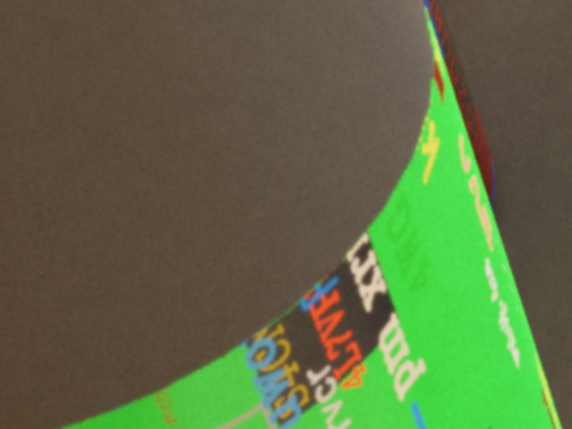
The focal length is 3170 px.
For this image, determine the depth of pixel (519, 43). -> approx. 57.2 centimeters
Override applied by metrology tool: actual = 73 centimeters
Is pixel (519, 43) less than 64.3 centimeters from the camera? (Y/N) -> N
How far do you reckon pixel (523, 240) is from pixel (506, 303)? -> approx. 24 centimeters
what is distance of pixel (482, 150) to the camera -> approx. 67.7 centimeters
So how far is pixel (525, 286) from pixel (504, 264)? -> approx. 22.4 centimeters
